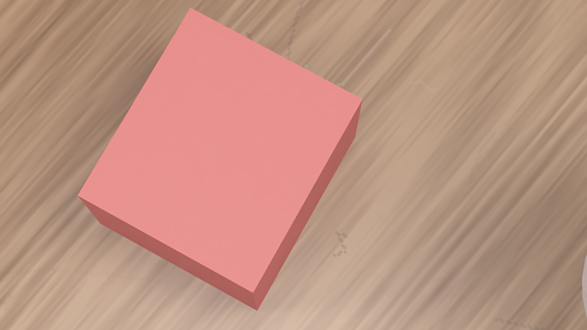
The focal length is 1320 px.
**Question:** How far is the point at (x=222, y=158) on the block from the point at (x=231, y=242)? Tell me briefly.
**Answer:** About 0.7 in.

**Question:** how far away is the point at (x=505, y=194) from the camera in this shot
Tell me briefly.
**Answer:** About 11.5 in.

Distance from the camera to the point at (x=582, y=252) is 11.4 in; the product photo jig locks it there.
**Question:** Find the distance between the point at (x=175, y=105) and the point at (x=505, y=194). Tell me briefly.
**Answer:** I get 3.1 in.

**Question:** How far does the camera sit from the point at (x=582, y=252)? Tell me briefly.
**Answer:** That's given as 11.4 in.

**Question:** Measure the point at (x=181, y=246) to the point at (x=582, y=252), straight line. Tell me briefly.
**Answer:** Straight line: 3.6 in.

